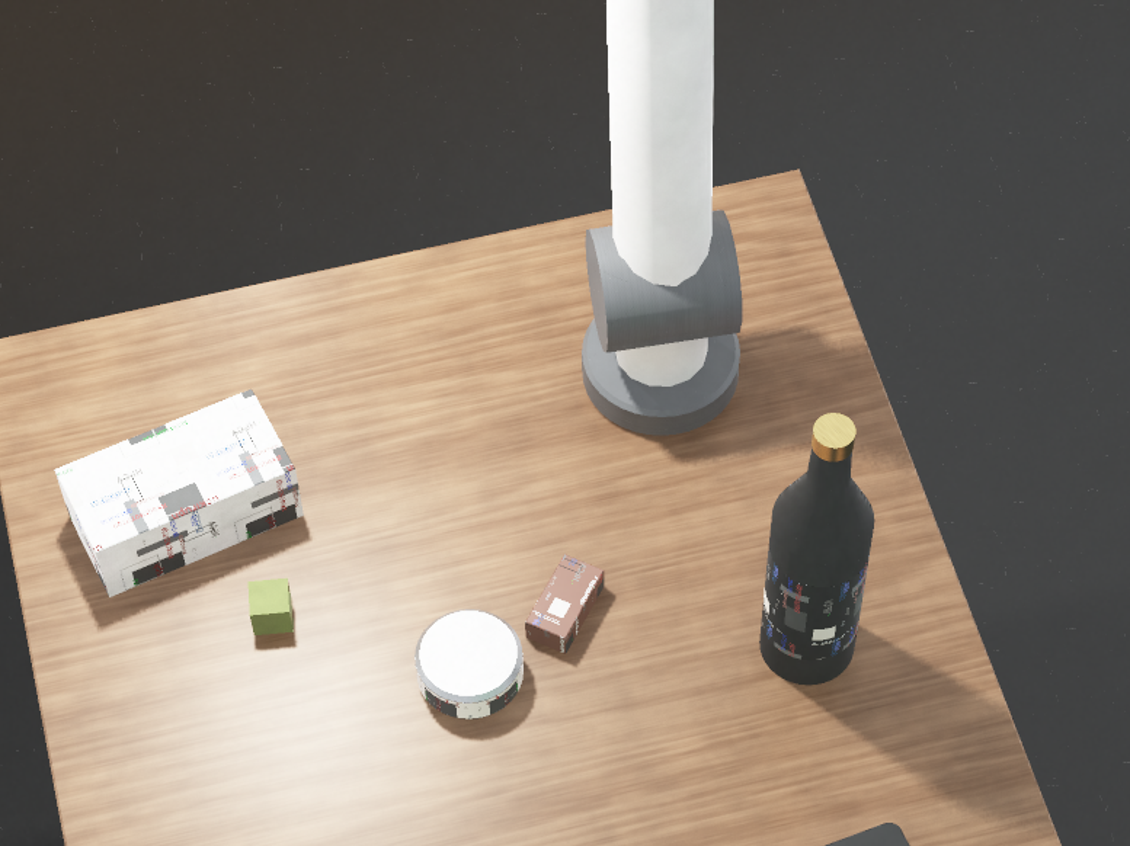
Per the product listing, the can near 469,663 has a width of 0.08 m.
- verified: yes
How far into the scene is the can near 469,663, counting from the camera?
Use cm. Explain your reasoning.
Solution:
Real span ≈ 8.0 cm, as given
Edge pixels: (415, 664), (522, 664)
Span in pixels = 522 - 415 = 107 px
Focal length ≈ 2690 px
Depth = focal length * real span / span in pixels = 2690 * 8.0 / 107 = 201.1 cm
